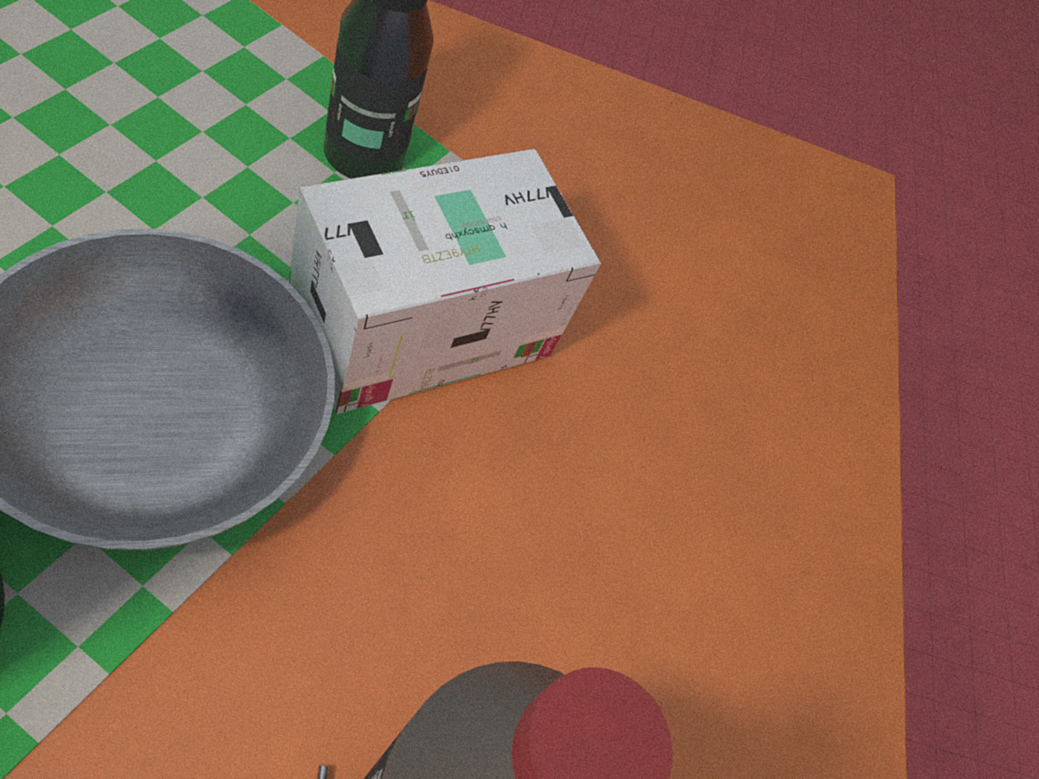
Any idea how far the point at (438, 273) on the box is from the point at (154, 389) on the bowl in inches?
The direct distance between the point at (438, 273) on the box and the point at (154, 389) on the bowl works out to 5.2in.
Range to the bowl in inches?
The distance between the lens and the bowl is 16.2in.
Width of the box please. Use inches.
The span of the box from edge to edge is 4.9in.
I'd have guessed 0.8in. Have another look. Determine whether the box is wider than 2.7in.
yes
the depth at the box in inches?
The camera is separated from the box by 15.4in.
